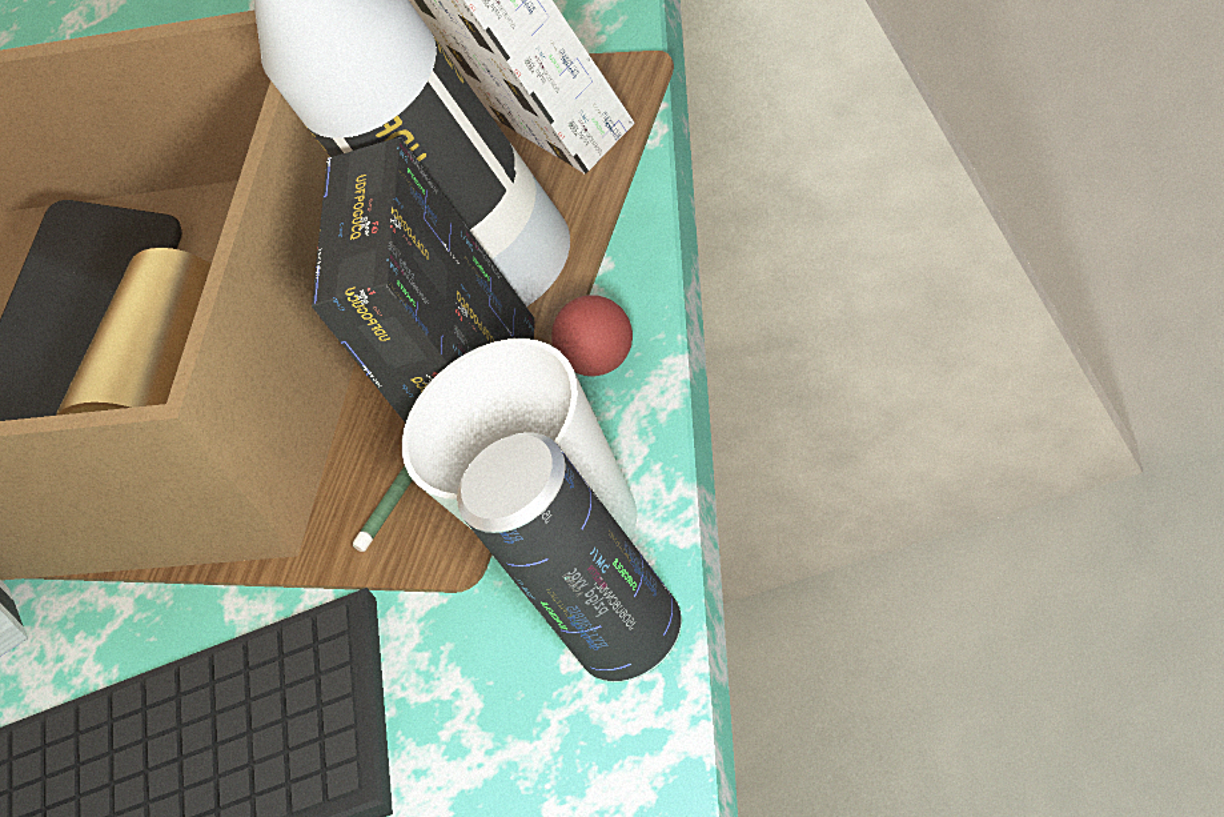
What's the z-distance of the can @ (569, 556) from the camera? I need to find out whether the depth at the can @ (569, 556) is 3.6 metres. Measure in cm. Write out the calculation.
Real size ≈ 5.2 cm
Edge pixels: (524, 593), (616, 522)
Apparent size = √((616 − 524)² + (593 − 522)²) = 116 px
Focal length ≈ 4030 px
Distance from the camera = focal length × real size / apparent size = 4030 × 5.2 / 116 = 180.7 cm
